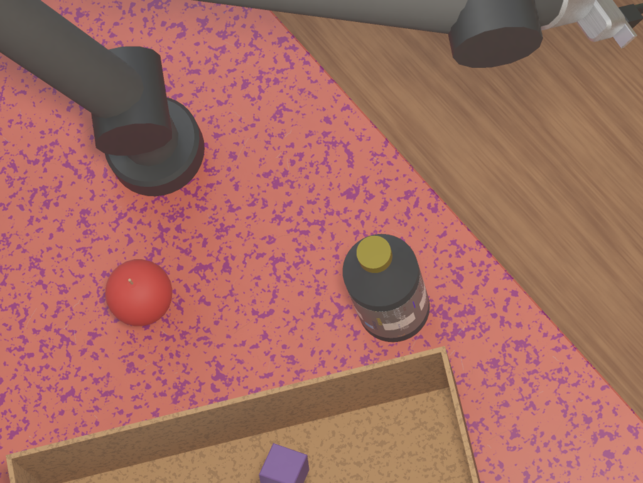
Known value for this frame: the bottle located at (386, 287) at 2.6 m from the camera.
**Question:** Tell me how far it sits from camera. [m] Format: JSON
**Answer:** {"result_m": 2.6}

